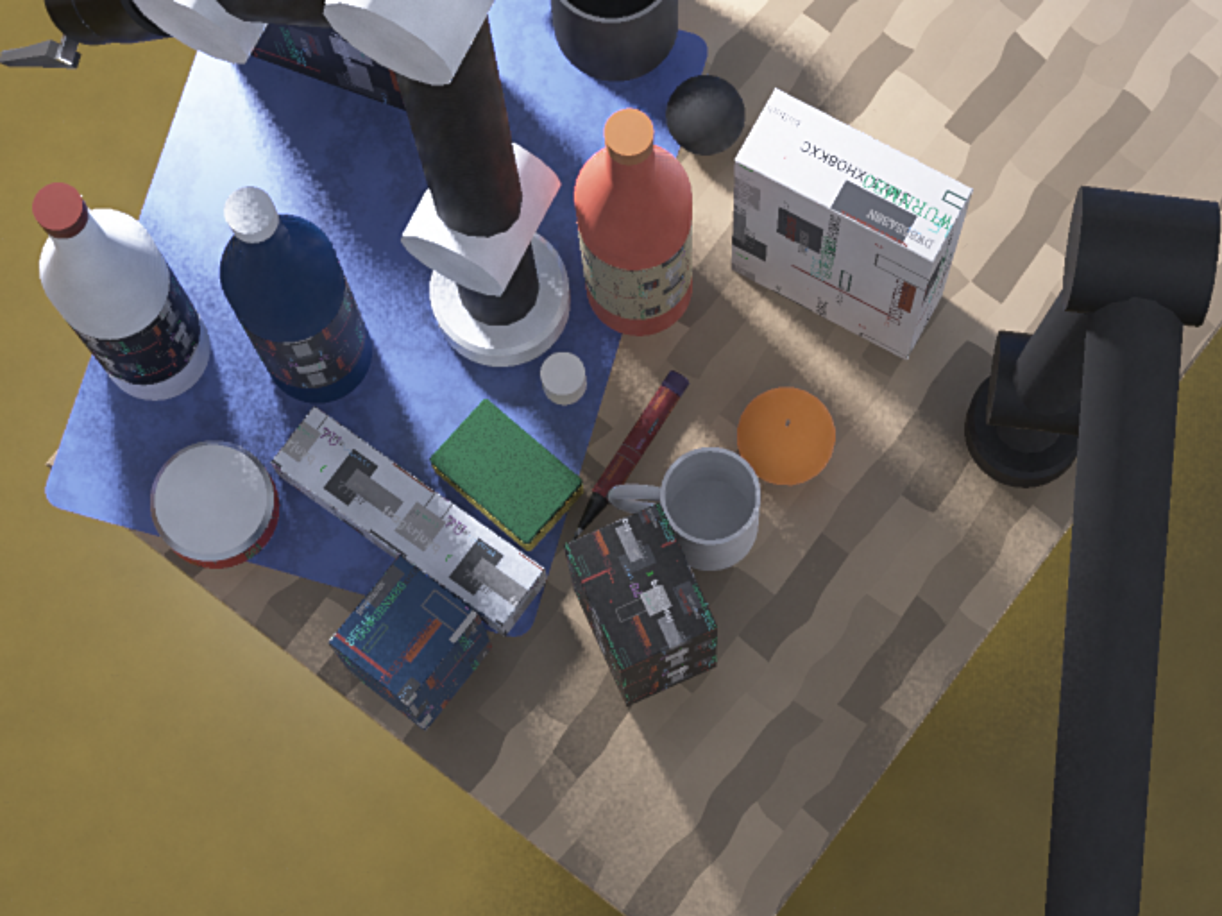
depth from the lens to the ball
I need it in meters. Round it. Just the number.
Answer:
1.9
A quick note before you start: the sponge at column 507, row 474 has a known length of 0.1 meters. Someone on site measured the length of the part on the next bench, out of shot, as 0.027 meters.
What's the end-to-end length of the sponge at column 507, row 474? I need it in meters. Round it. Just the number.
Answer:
0.1
